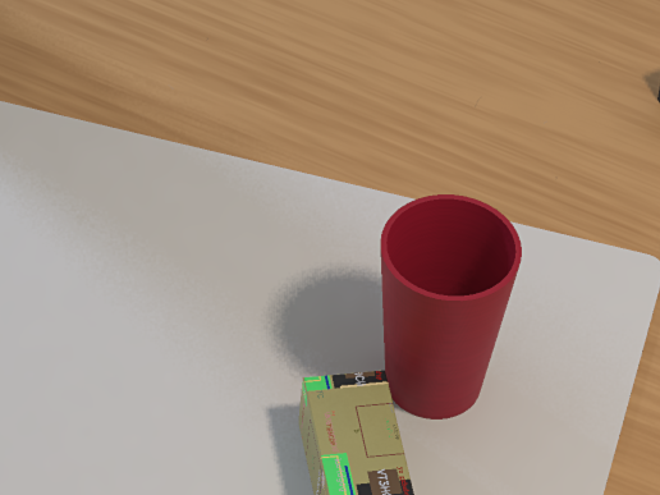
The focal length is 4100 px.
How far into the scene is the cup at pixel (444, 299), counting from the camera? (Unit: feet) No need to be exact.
approx. 6 ft
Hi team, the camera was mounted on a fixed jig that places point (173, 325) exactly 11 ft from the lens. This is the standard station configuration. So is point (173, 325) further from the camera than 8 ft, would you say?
yes
